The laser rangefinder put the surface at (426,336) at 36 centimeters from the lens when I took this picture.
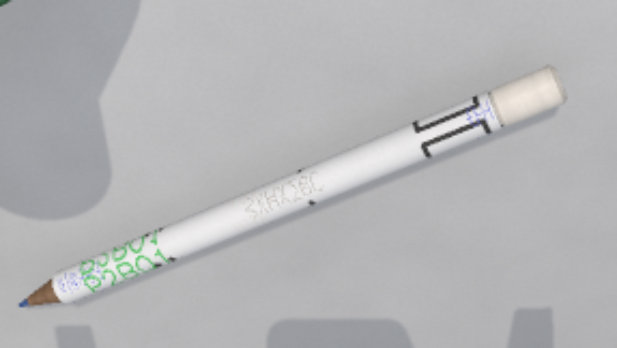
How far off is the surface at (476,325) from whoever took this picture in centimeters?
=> That's 35.7 centimeters.
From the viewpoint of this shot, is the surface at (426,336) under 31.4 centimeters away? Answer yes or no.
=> No.
